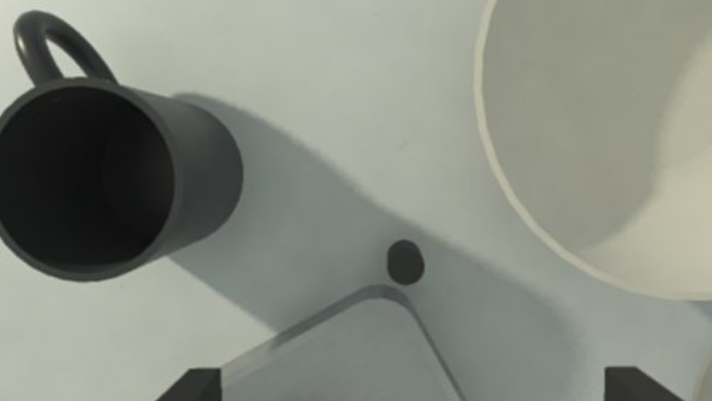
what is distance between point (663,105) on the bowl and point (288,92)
170 mm
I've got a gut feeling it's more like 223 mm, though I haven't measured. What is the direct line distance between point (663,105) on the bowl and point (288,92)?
170 mm
